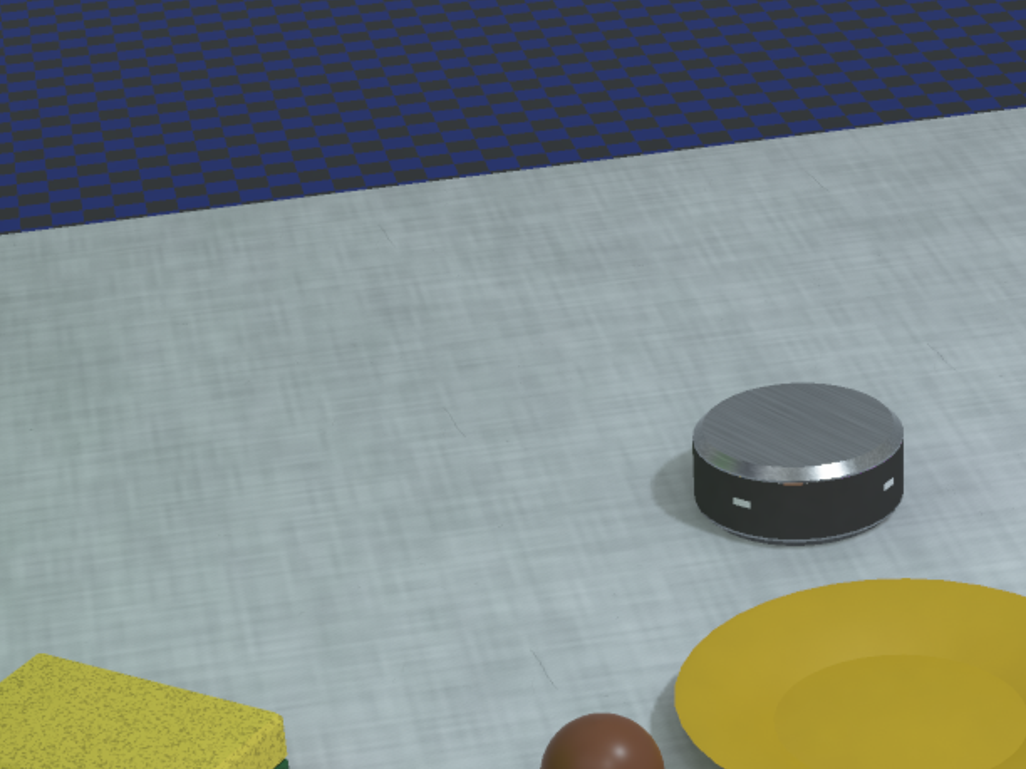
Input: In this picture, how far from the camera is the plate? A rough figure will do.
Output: 110 centimeters
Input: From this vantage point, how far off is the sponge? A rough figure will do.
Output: 106 centimeters
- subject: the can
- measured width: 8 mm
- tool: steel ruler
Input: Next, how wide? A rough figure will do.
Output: It looks closer to 8 centimeters, so I'd double-check that 8 mm.
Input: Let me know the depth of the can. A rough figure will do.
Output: 120 centimeters
